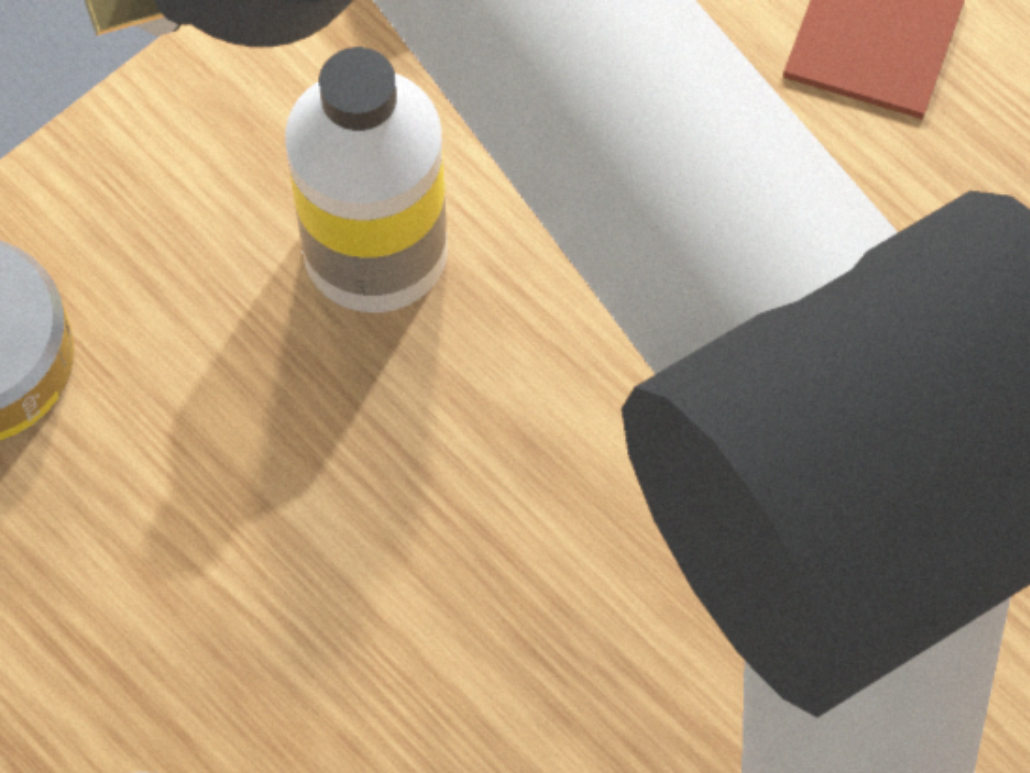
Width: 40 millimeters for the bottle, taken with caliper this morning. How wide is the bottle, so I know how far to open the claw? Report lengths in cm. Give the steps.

Real size = 4.0 cm, as given
There's nothing to calculate: the width is 4.0 cm.
